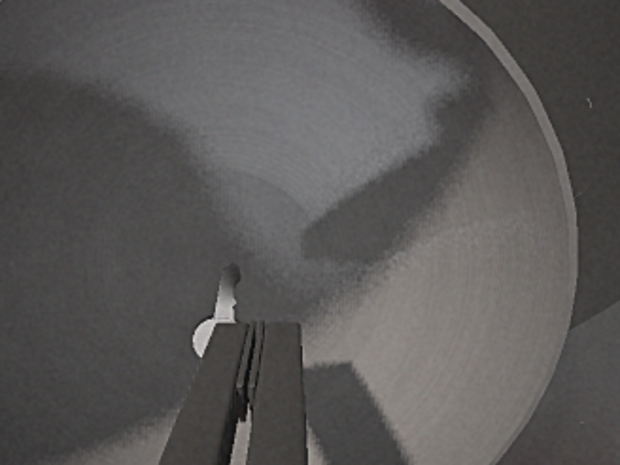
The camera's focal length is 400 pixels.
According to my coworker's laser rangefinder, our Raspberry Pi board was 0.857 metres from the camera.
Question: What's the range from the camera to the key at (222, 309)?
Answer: Depth: 0.13 metres.

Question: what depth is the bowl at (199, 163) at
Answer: It's 0.119 metres away.

